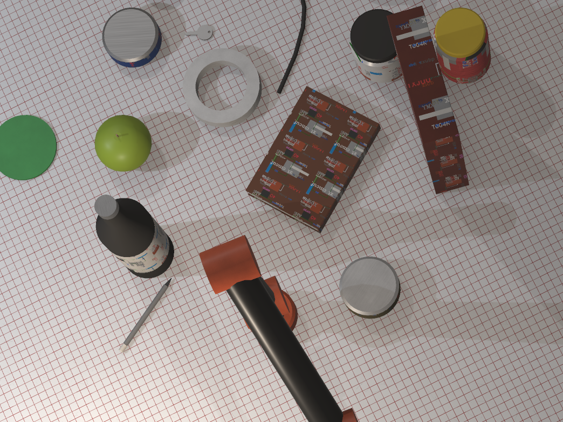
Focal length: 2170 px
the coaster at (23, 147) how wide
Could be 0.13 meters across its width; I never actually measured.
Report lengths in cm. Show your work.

Distance ≈ 322.3 cm
Edge pixels: (0, 171), (47, 124)
Span in the image = √((47 − 0)² + (171 − 124)²) = 66 px
Real span = distance × span in the image / focal length = 322.3 × 66 / 2170 = 9.8 cm
